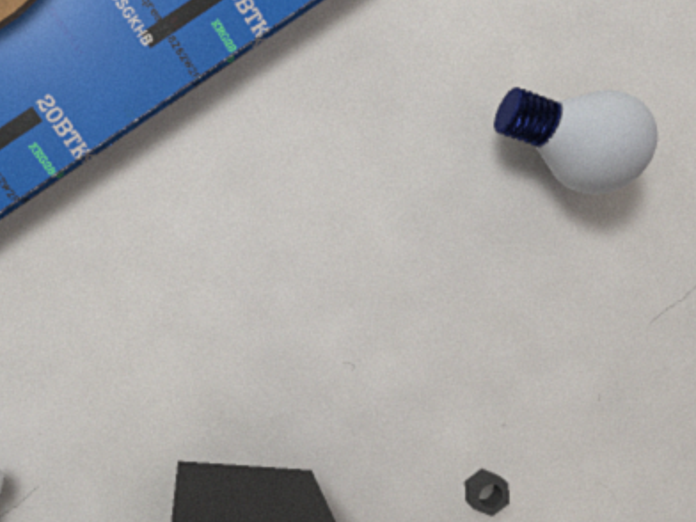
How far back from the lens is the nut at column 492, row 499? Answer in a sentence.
Relative to the camera, the nut at column 492, row 499 sits at a depth of 211 millimeters.
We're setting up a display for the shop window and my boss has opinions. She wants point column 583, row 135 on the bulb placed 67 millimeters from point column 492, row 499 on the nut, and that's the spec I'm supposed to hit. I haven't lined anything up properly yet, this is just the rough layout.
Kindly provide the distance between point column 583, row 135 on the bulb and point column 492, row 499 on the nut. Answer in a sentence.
The Euclidean distance from point column 583, row 135 on the bulb to point column 492, row 499 on the nut measures 120 millimeters.
